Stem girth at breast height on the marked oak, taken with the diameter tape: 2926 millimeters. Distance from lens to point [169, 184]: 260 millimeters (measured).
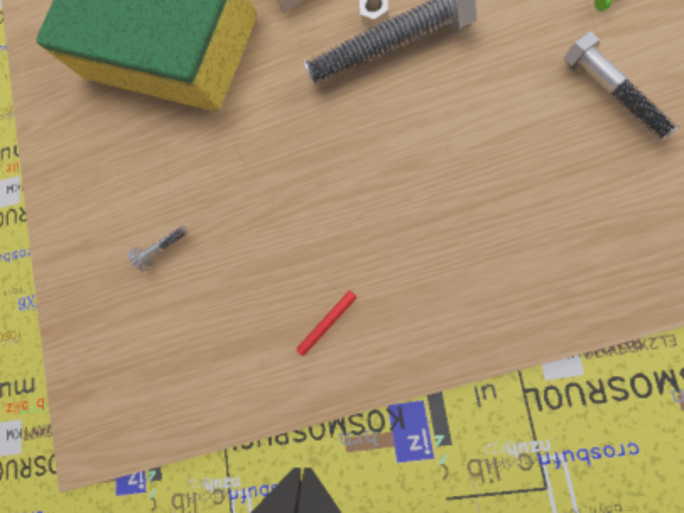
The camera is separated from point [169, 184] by 260 millimeters.
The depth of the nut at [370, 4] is 252 millimeters.
